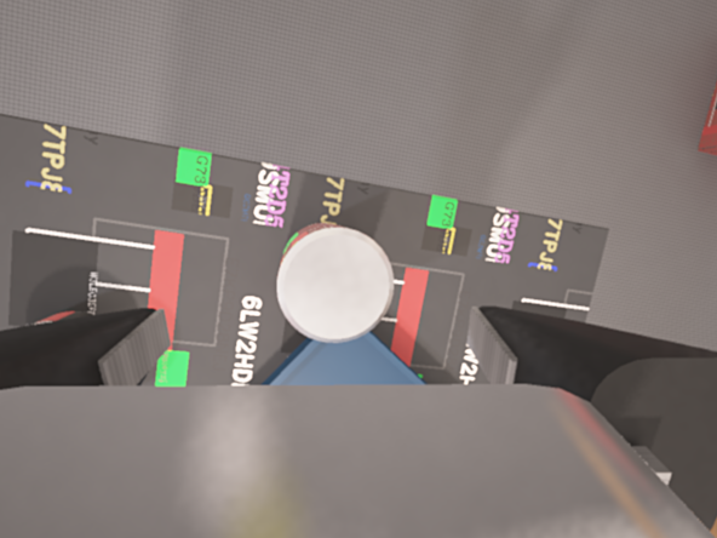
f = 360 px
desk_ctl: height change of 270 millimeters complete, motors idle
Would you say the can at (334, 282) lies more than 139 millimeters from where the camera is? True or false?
true
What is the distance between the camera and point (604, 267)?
1441 millimeters
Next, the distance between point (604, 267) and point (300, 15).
1430 millimeters
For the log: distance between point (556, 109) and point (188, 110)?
1256 millimeters
